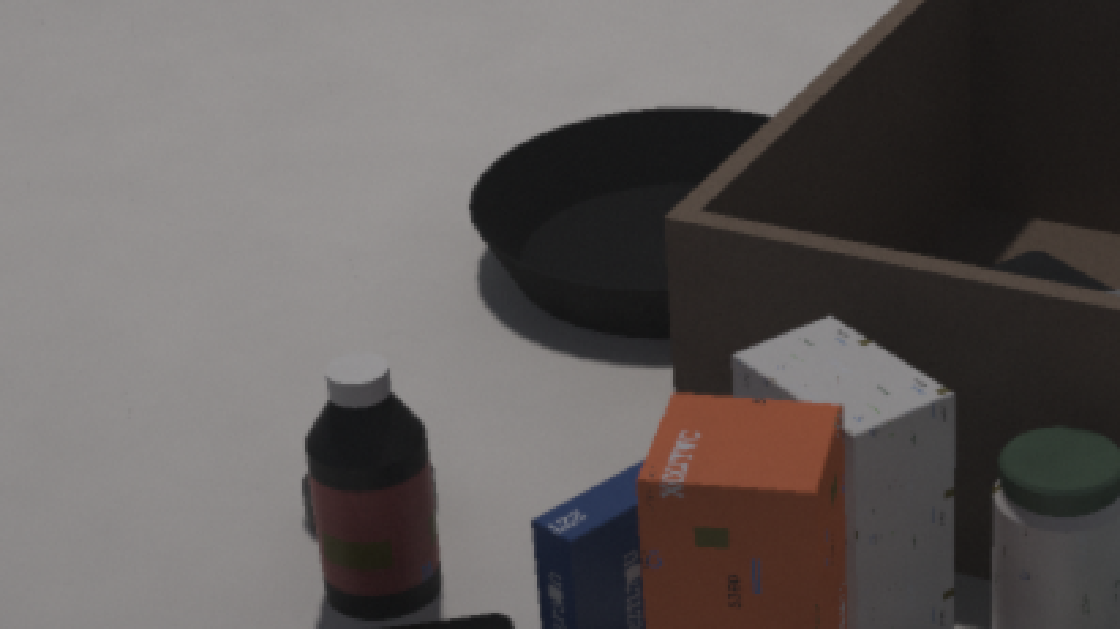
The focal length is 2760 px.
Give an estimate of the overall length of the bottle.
14 centimeters.
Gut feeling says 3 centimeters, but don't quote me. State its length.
14 centimeters.
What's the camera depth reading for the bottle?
132 centimeters.
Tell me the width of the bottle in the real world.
6 centimeters.
